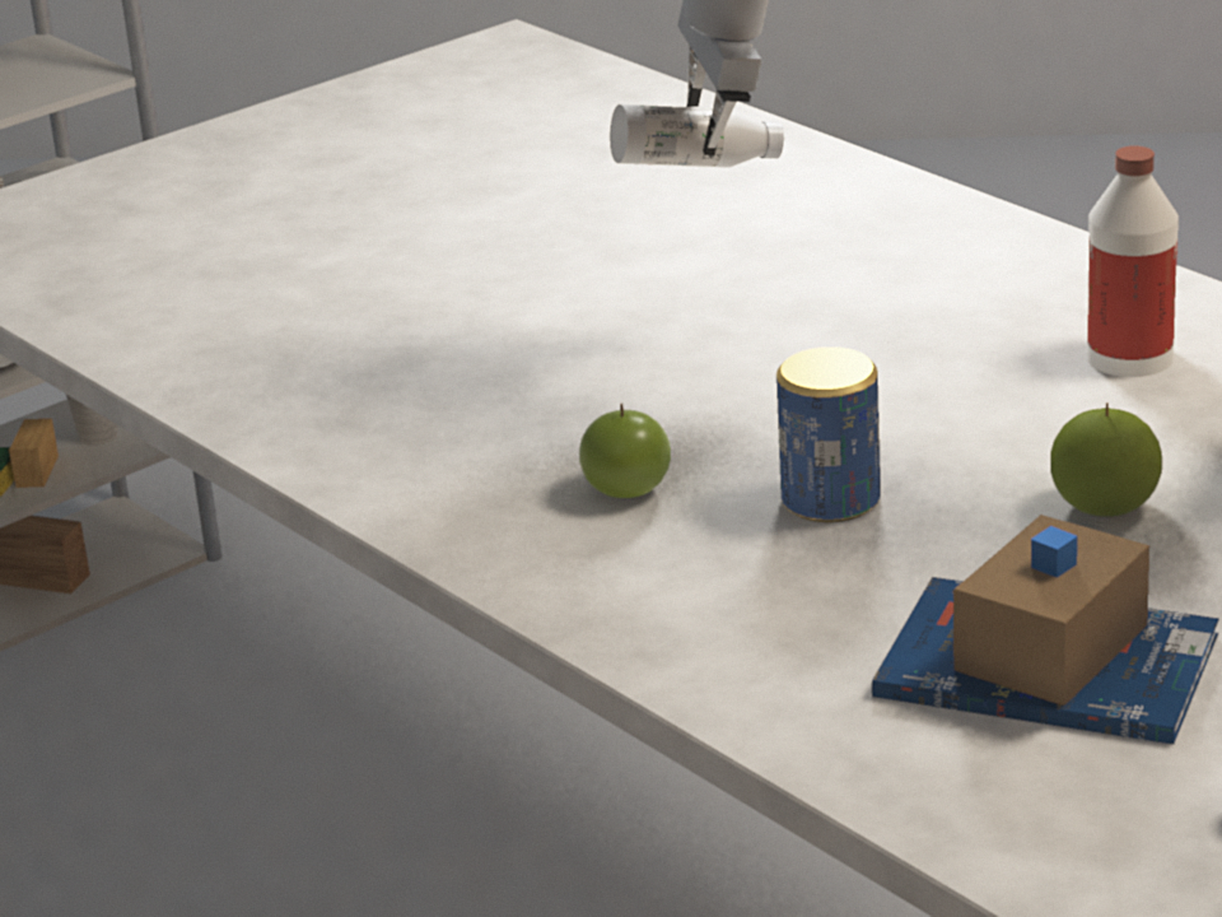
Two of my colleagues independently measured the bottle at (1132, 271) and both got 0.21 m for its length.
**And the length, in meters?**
0.21 m

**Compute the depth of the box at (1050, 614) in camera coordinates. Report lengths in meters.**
2.13 m

